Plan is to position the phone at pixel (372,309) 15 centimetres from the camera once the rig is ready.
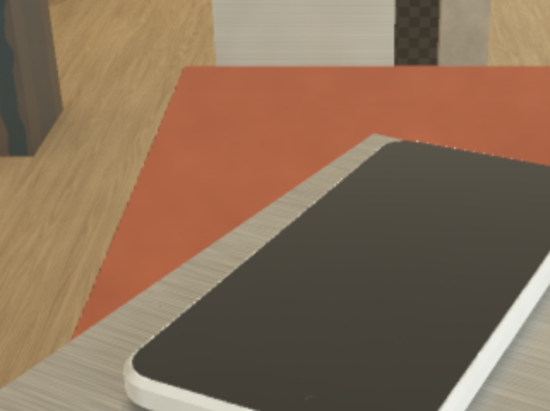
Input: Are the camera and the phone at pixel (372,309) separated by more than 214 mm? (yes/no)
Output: yes
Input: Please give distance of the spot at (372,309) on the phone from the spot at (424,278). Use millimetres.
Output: 20 mm
